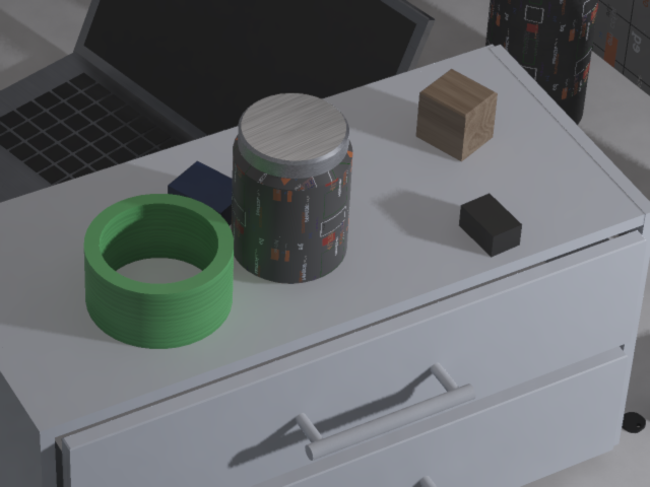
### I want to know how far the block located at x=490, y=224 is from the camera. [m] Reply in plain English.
The block located at x=490, y=224 sits about 1.76 meters away.

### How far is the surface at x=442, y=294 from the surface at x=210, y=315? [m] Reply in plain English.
roughly 0.16 meters

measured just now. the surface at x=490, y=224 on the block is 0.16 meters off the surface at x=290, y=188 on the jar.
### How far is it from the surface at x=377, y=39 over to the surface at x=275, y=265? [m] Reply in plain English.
It comes to 0.39 meters.

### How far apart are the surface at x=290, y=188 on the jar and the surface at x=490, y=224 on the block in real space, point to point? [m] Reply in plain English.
Straight line: 0.16 meters.

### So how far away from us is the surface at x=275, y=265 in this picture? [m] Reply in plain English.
Depth: 1.74 meters.

